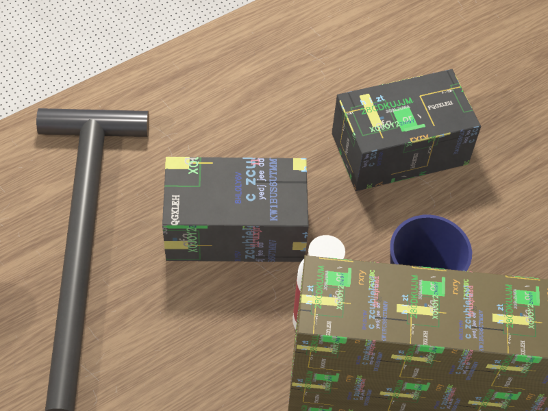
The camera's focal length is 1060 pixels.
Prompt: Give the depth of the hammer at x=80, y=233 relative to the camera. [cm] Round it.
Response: ~99 centimetres

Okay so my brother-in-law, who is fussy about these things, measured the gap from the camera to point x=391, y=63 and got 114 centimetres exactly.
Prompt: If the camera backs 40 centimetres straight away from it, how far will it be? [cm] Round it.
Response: 154 centimetres

